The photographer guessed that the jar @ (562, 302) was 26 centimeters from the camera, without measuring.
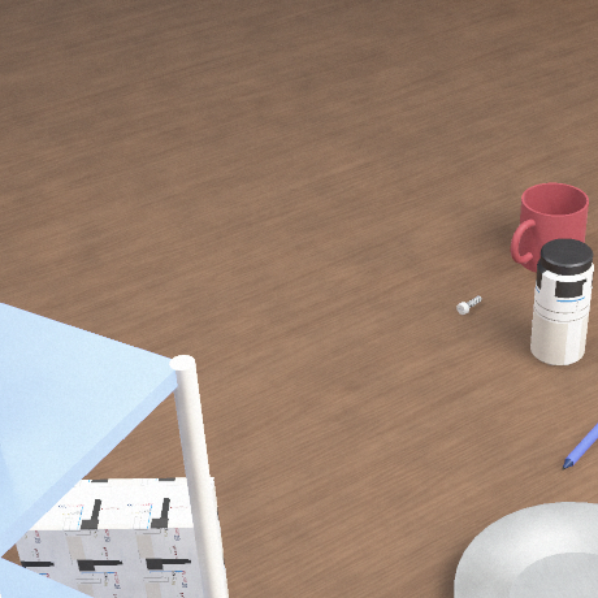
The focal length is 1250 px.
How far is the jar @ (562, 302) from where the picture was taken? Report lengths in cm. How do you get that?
Actual size ≈ 14.8 cm
Edges: (555, 364), (568, 239)
Size in pixels = √((568 − 555)² + (364 − 239)²) = 126 px
Distance from the camera = focal length × actual size ÷ size in pixels = 1250 × 14.8 ÷ 126 = 146.8 cm
